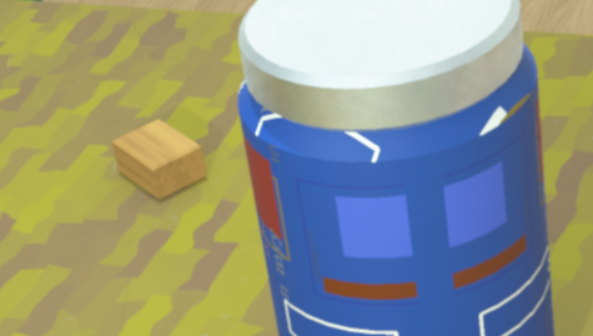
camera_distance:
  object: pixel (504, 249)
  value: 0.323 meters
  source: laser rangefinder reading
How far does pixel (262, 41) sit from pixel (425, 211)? ~0.045 meters
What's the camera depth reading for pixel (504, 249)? 0.323 meters
